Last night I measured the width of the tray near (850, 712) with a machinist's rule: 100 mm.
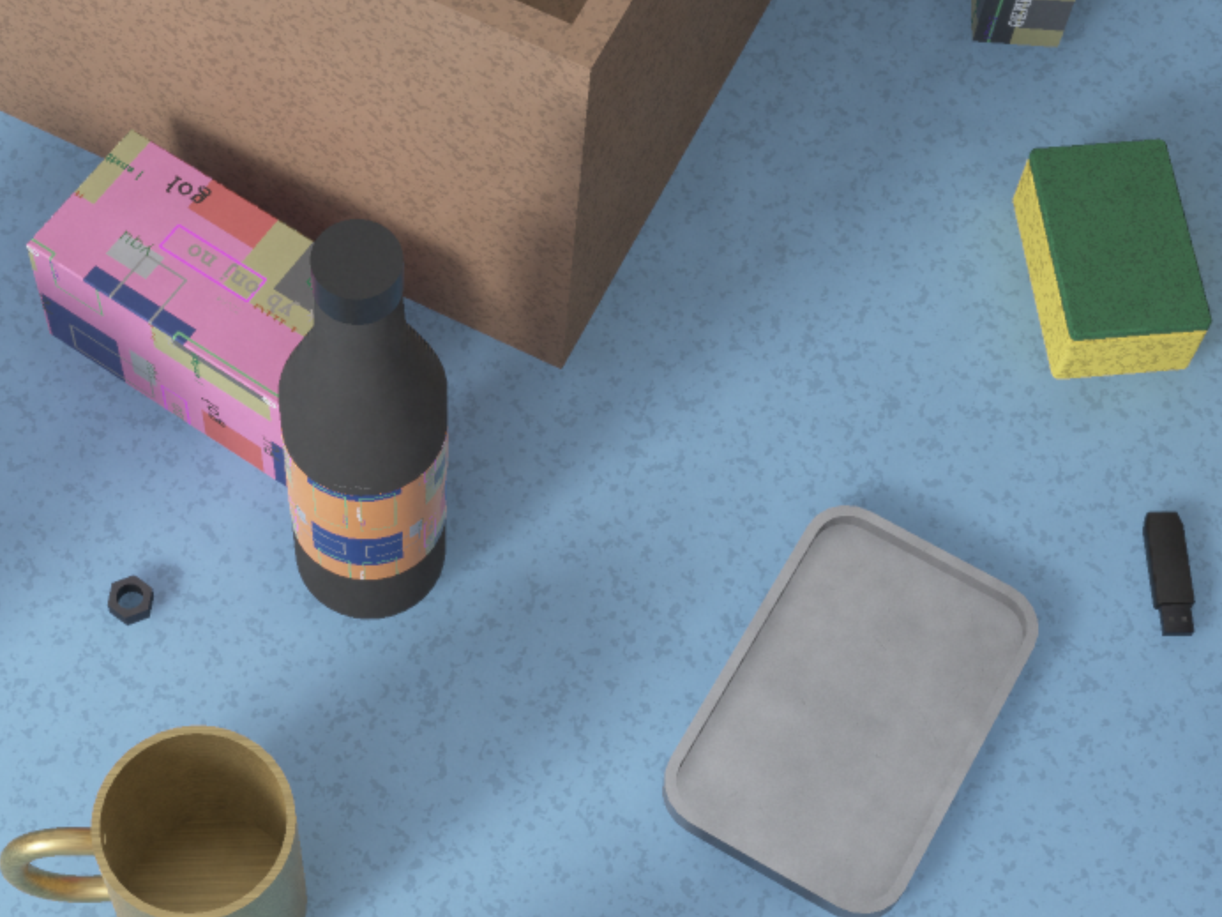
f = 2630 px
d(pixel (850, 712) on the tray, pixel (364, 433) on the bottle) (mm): 243
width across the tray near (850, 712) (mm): 100
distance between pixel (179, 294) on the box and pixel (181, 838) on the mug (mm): 207
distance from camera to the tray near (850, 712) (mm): 1022
